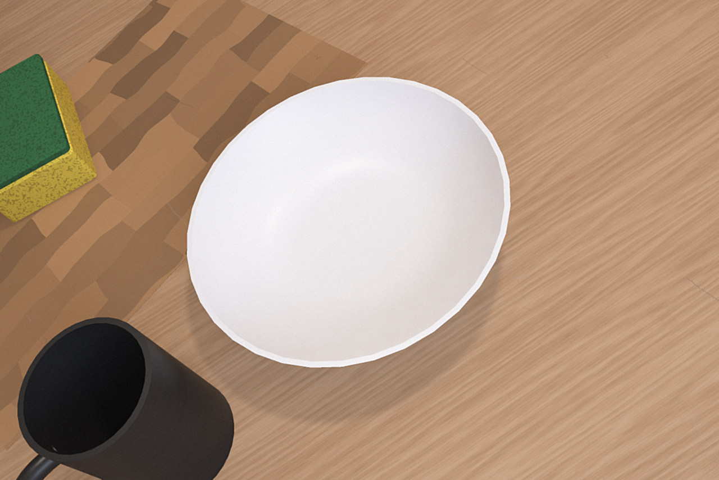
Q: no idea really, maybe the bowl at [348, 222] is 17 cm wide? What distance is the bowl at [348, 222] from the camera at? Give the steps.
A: Actual span: about 18.3 cm
Opposite edges: (203, 305), (494, 138)
Apparent span = sqrt((494 - 203)^2 + (305 - 138)^2) = 336 px
Focal length: about 750 px
Distance = focal length * actual span / apparent span = 750 * 18.3 / 336 = 40.8 cm
